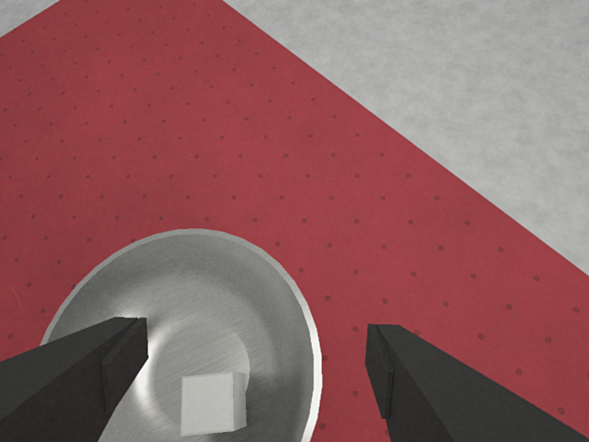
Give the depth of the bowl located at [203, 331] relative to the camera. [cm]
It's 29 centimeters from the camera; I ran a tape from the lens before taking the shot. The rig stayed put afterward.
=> 29
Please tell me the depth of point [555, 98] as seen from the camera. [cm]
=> 182.1
